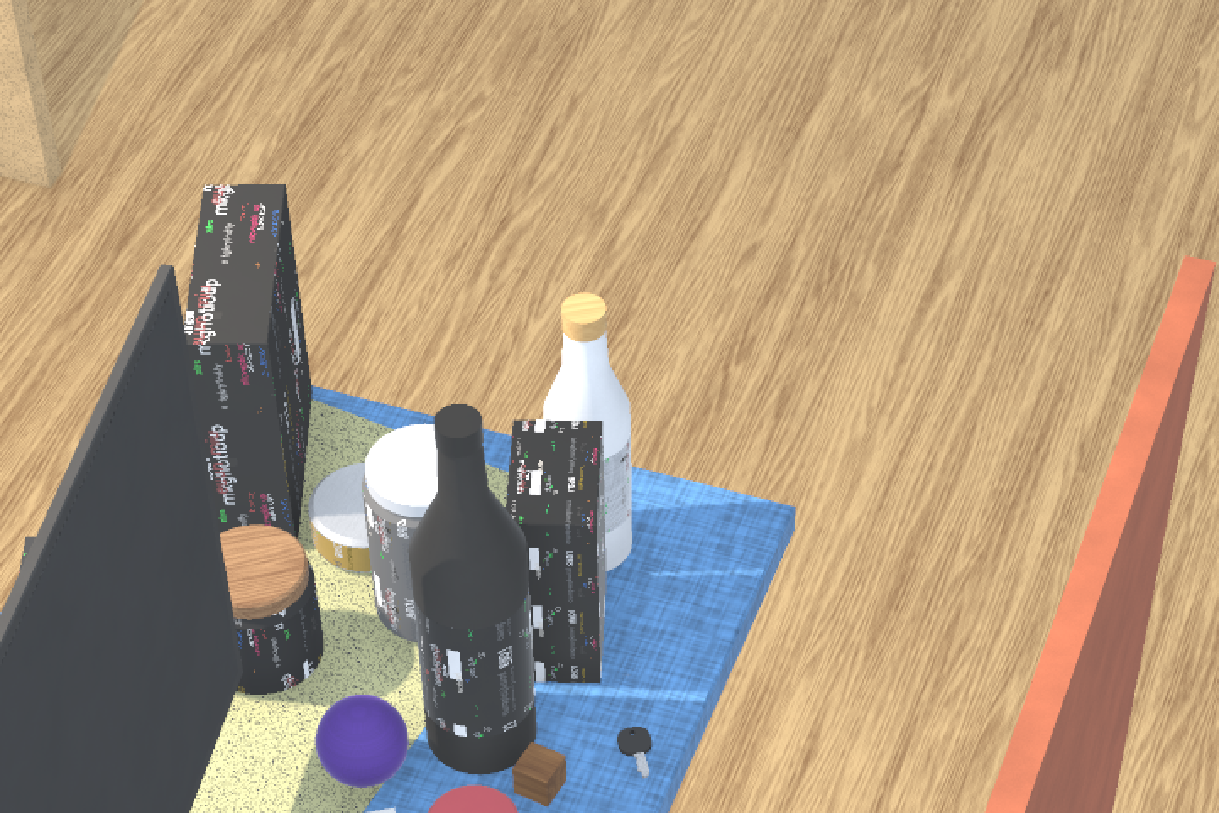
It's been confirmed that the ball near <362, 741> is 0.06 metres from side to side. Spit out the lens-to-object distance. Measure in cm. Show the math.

Physical size = 6.0 cm (as stated)
Edge pixels: (317, 741), (408, 741)
Size in pixels = 408 - 317 = 91 px
Focal length ≈ 2910 px
Depth = focal length * physical size / size in pixels = 2910 * 6.0 / 91 = 191.9 cm
